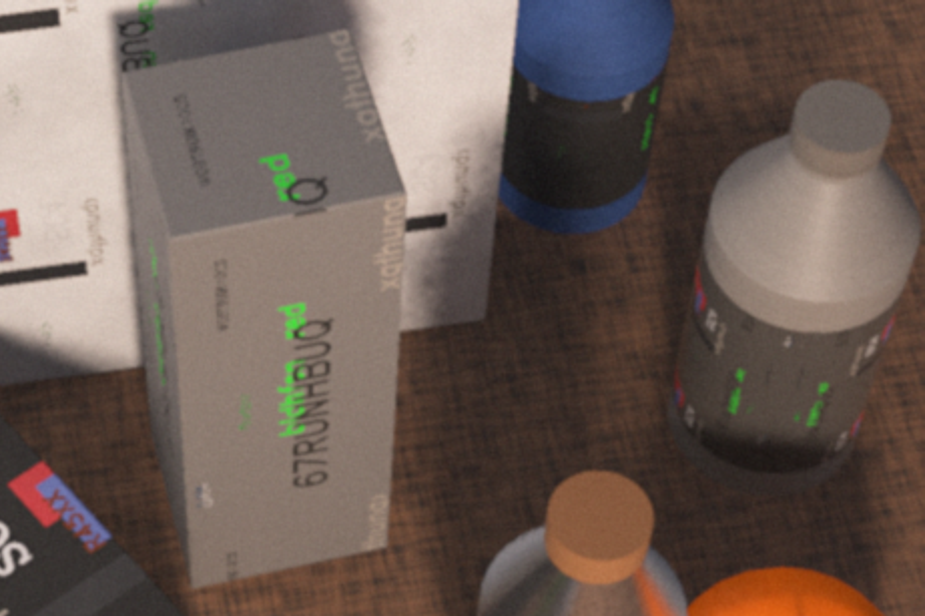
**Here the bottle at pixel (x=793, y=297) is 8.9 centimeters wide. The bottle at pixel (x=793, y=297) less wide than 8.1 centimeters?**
No

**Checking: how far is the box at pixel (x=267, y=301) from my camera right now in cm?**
106.5 centimeters

